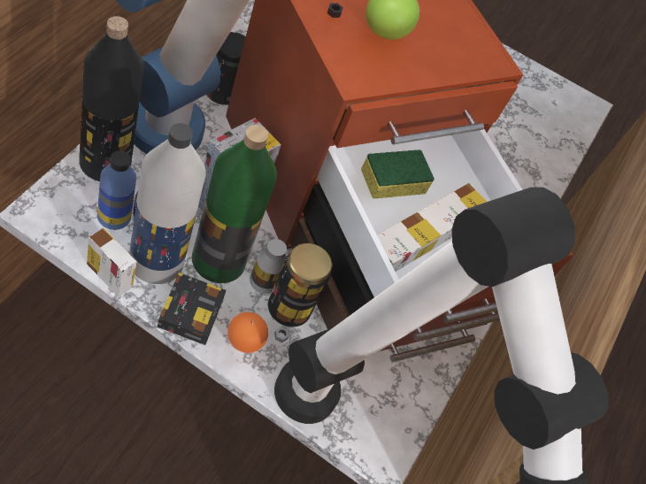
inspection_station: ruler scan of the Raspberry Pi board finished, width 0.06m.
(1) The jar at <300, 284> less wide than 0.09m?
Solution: Yes
